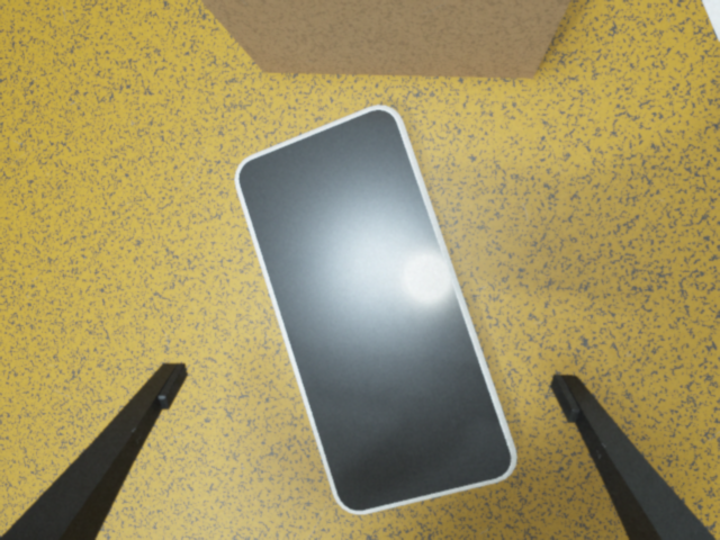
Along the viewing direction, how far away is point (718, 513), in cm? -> I'd estimate 15 cm.
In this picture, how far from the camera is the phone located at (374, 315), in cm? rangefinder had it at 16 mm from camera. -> About 16 cm, going by the photo. Is 16 mm a typo?
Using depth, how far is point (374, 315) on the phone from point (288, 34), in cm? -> Looks like 10 cm.
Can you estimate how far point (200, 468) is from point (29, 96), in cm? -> It comes to 18 cm.
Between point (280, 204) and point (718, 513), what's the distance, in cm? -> Straight line: 19 cm.
